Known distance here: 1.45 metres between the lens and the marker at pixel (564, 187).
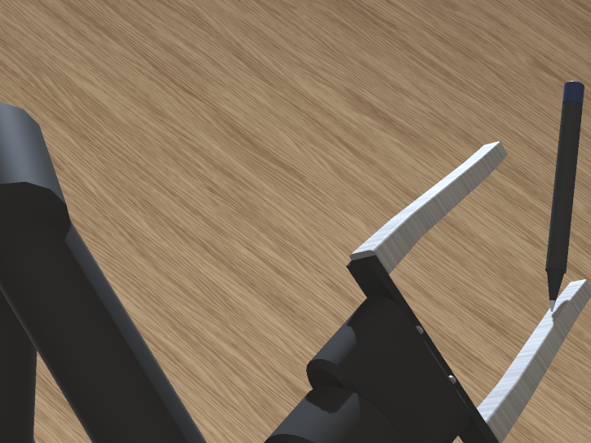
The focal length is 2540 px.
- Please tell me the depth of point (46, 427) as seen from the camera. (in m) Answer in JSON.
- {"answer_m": 3.02}
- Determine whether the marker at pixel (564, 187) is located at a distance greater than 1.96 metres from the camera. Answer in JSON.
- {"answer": false}
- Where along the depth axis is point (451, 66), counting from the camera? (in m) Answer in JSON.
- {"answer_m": 3.73}
